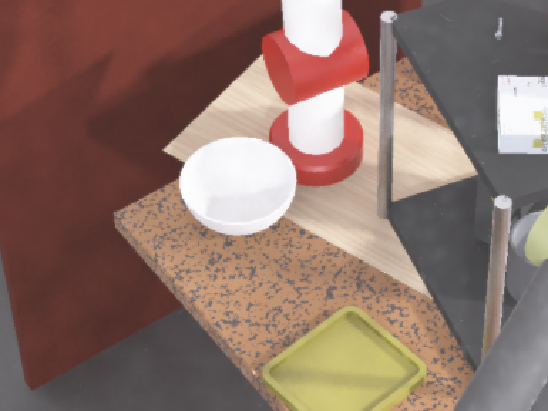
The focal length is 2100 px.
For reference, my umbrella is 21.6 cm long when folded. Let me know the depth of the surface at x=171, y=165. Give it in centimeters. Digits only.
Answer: 305
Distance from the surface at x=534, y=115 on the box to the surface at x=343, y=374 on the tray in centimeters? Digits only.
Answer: 40
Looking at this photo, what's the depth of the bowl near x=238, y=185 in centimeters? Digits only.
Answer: 250
